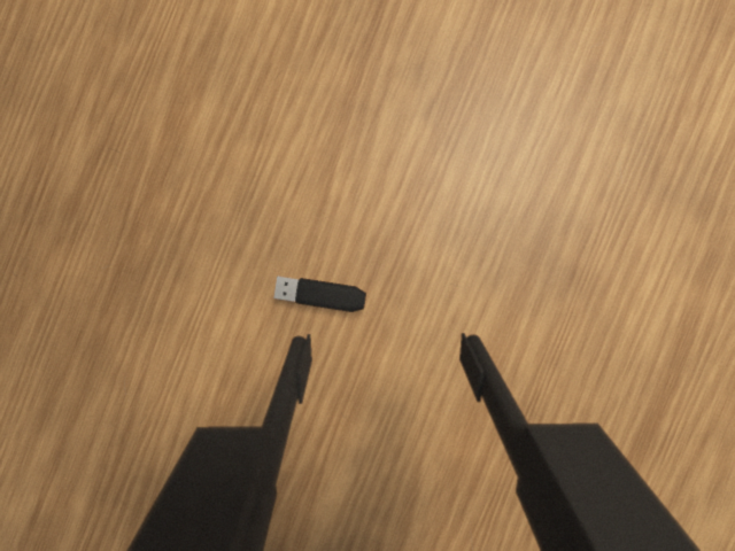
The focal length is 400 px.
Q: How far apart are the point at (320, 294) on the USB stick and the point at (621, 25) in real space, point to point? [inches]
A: 8.3 inches
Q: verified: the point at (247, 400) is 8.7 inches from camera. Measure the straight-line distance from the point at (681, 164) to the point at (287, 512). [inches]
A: 10.9 inches
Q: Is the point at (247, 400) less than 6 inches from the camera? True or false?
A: False
